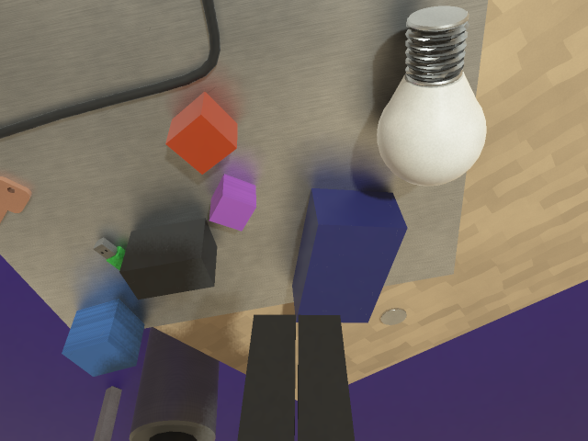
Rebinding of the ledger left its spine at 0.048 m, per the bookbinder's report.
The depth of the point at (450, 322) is 0.386 m.
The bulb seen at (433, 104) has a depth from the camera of 0.189 m.
